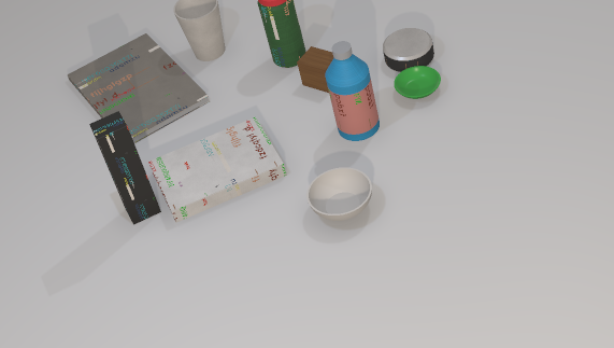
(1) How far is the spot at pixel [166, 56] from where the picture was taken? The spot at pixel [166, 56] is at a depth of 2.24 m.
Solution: 2.24 m
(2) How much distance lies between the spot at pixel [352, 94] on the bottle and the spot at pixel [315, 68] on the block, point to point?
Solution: 0.16 m
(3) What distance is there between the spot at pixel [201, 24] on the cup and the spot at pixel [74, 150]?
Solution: 0.3 m
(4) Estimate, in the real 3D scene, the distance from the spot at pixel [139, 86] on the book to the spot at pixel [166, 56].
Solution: 0.08 m
